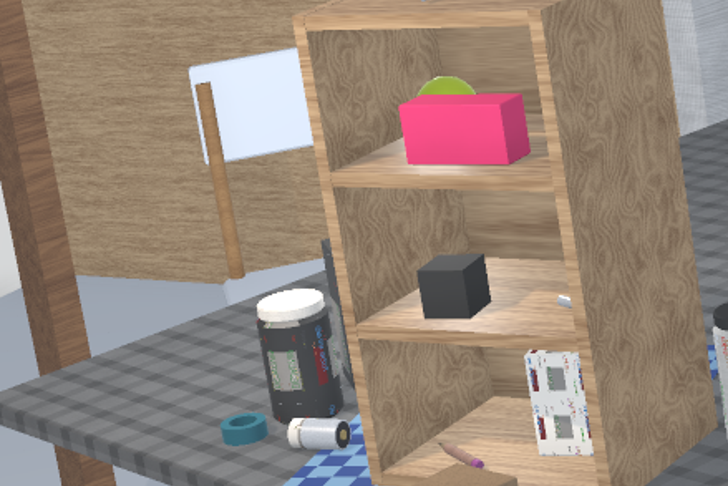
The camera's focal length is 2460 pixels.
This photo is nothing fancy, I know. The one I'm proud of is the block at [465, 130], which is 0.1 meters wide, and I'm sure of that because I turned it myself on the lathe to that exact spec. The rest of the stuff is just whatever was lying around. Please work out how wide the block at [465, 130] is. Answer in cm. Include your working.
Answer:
Actual span = 10.0 cm (your figure)
No estimate is needed, so the answer is 10.0 cm.
